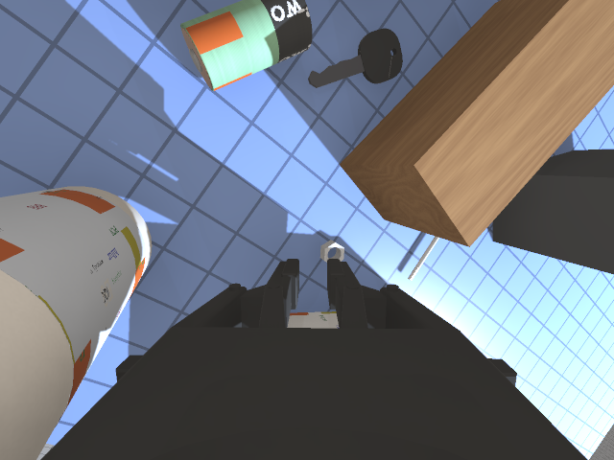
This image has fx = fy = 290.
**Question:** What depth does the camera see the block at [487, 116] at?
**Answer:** That's 11.3 cm.

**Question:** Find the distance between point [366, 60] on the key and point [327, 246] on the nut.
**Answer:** My estimate is 10.5 cm.

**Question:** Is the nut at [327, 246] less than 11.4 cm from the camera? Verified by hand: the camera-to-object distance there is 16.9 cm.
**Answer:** no

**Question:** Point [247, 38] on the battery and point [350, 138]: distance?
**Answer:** Straight line: 7.5 cm.

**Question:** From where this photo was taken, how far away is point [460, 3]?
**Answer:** It's 17 cm away.

